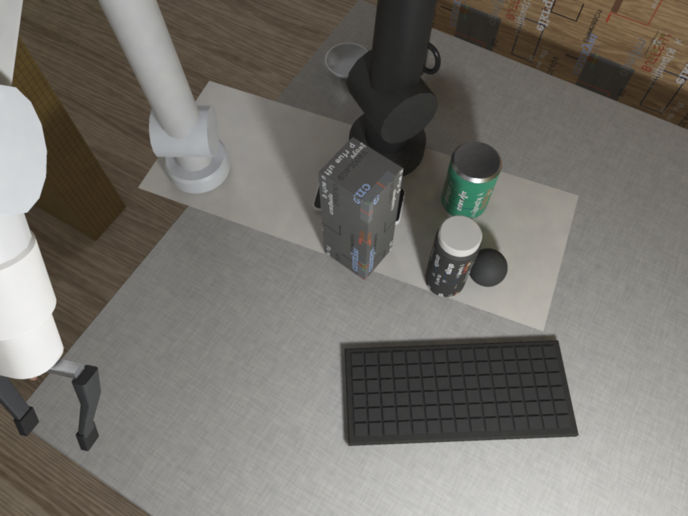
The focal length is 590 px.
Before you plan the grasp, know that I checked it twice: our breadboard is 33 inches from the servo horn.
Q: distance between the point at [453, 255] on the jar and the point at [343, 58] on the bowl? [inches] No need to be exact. 20
